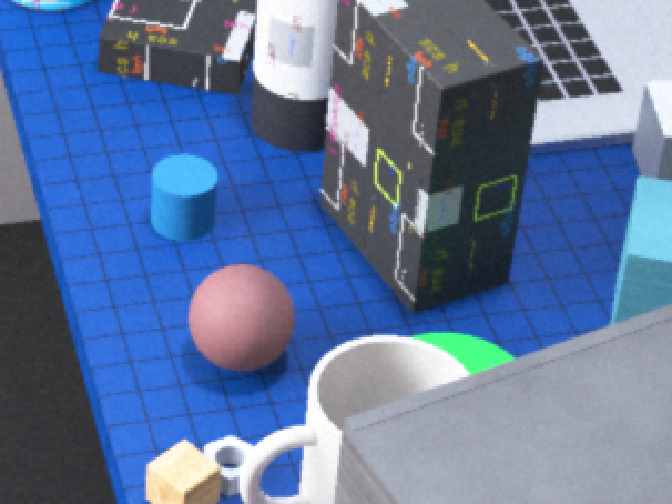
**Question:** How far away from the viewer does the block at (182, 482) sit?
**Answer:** About 115.2 cm

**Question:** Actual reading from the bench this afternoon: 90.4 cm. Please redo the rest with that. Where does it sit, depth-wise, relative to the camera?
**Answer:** 90.4 cm

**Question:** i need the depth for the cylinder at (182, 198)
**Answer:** About 102.6 cm

